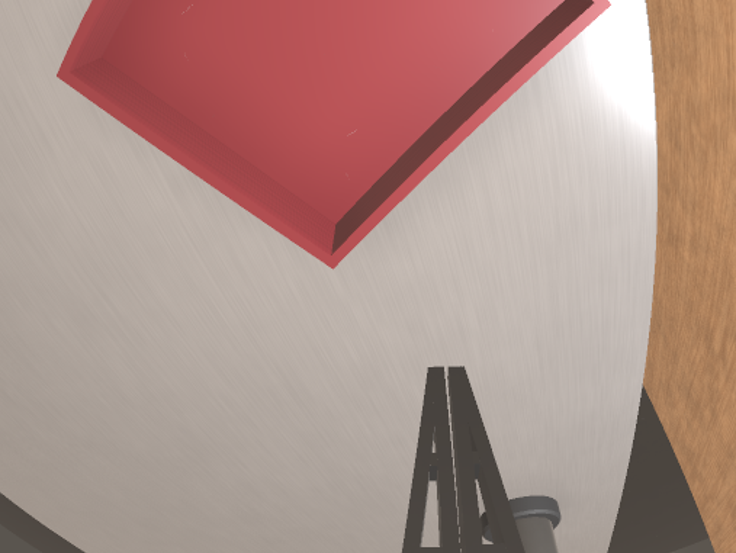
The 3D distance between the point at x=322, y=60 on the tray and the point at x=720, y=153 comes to 74.4 centimetres.
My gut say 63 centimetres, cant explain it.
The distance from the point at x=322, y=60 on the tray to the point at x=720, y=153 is 74.4 centimetres.
